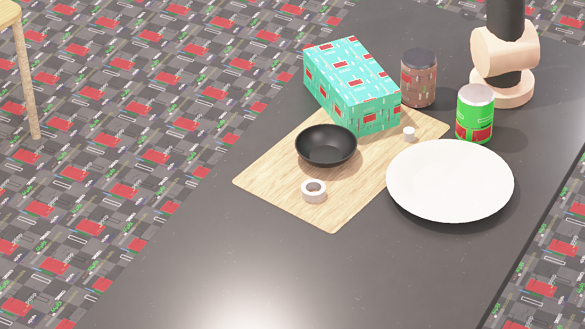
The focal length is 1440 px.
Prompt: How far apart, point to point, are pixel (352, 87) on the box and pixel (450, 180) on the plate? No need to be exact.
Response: 0.3 metres

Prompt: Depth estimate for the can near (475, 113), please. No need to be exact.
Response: 2.9 metres

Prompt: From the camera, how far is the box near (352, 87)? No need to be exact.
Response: 2.9 metres

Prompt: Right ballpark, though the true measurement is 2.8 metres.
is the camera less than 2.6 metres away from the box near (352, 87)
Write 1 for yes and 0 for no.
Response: 0

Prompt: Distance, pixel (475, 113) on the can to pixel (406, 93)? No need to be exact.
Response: 0.2 metres

